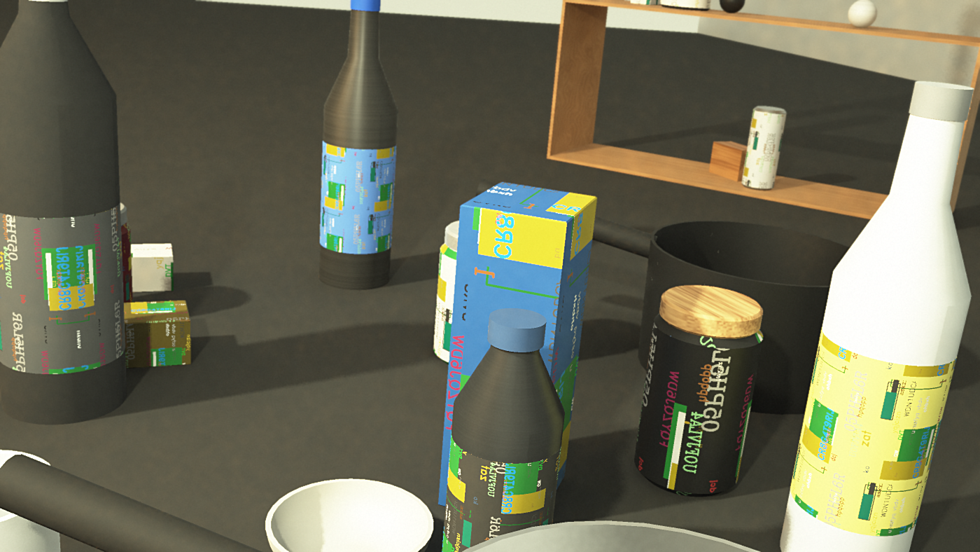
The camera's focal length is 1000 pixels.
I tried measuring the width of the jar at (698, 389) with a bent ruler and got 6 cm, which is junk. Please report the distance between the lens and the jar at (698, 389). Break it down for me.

Real span ≈ 7.3 cm
Endpoints: (644, 382), (751, 400)
Apparent span = sqrt((751 - 644)^2 + (400 - 382)^2) = 109 px
Distance = focal length * real span / apparent span = 1000 * 7.3 / 109 = 67.0 cm
